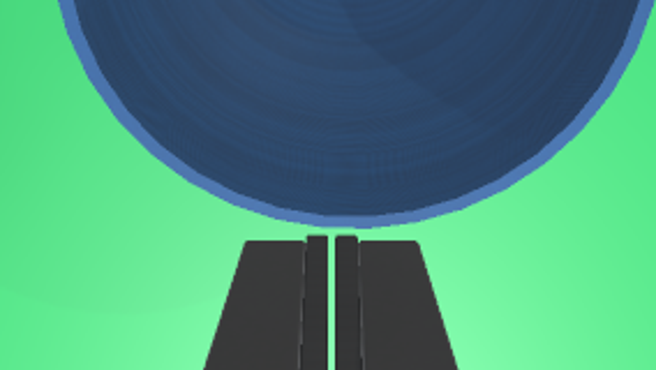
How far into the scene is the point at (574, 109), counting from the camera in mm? Estimated at 205 millimetres.
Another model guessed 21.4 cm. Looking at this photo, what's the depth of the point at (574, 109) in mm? Somewhere near 205 millimetres.
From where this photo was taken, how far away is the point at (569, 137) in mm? I'd say 206 millimetres.
